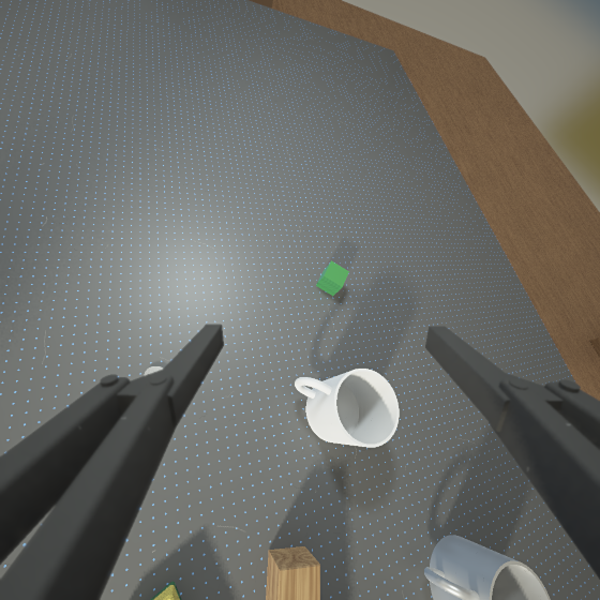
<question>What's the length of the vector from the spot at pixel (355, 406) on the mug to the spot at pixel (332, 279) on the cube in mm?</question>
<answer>198 millimetres</answer>
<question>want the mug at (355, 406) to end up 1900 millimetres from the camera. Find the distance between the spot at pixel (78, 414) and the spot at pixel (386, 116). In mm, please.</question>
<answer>964 millimetres</answer>
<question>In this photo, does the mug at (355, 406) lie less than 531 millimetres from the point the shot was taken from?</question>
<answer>yes</answer>
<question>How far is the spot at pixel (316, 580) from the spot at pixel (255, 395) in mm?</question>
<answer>193 millimetres</answer>
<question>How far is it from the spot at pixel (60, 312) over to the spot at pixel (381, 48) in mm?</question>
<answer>1270 millimetres</answer>
